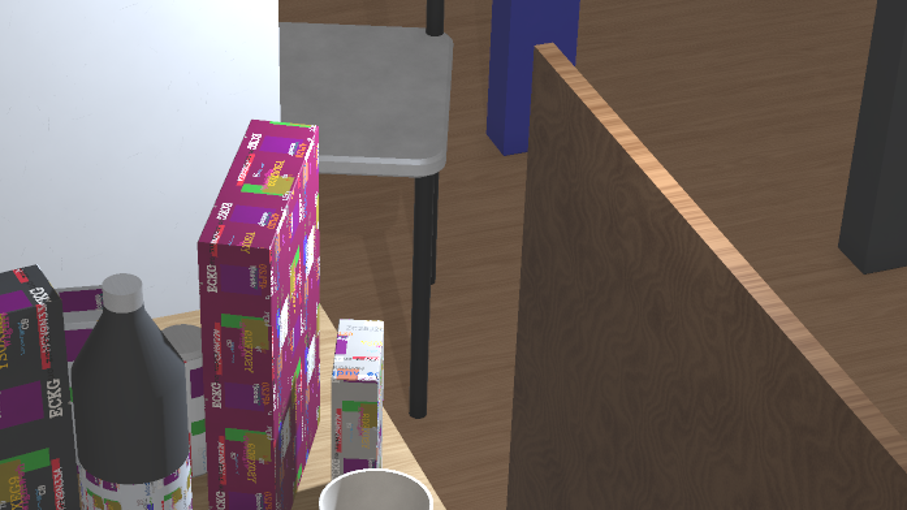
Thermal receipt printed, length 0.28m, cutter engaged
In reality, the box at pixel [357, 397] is 0.04m wide.
